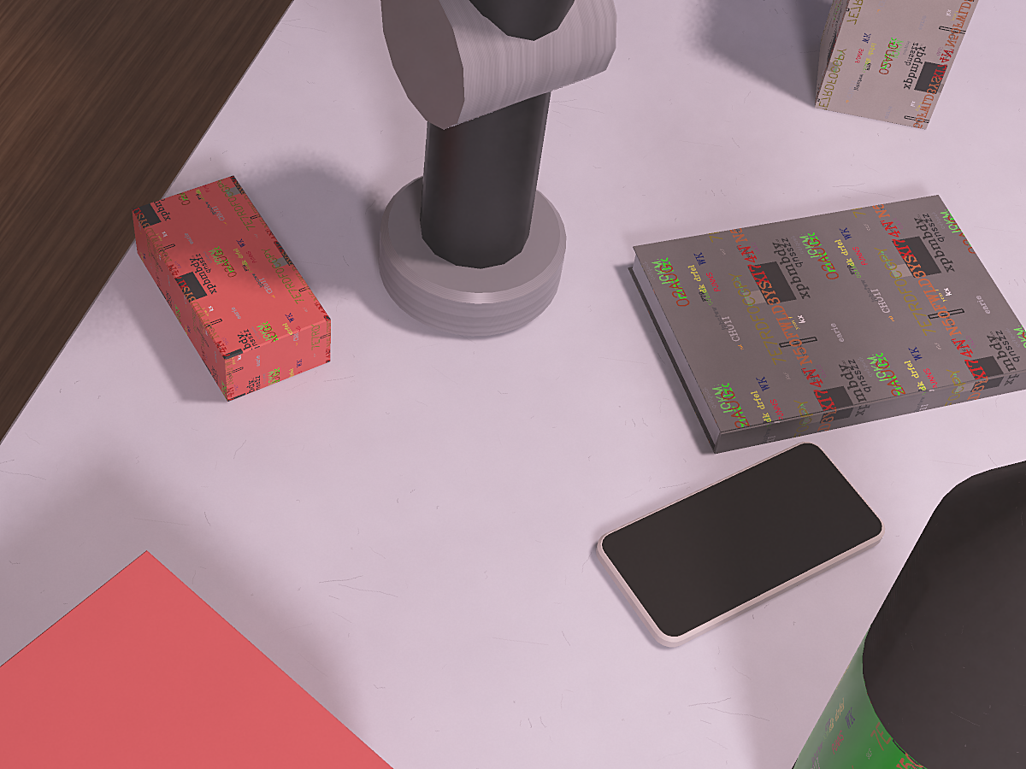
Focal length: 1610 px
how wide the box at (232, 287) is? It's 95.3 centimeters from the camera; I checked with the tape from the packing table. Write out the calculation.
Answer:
Distance: about 95.3 cm (from the question)
Edge pixels: (177, 317), (285, 252)
Apparent span = sqrt((285 - 177)^2 + (317 - 252)^2) = 126 px
True span = distance * apparent span / focal length = 95.3 * 126 / 1610 = 7.5 cm
